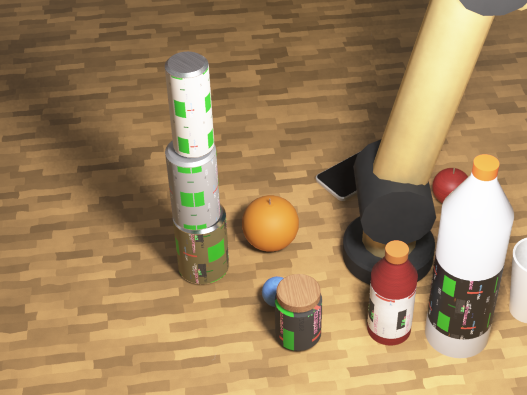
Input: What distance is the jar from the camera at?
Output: 1.29 m
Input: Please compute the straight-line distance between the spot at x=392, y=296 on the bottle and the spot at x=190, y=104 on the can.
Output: 0.36 m
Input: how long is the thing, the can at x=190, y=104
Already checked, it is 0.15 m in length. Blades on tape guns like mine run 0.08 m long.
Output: 0.15 m
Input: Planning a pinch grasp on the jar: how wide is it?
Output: 0.07 m
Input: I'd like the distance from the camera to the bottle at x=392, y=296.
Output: 1.39 m
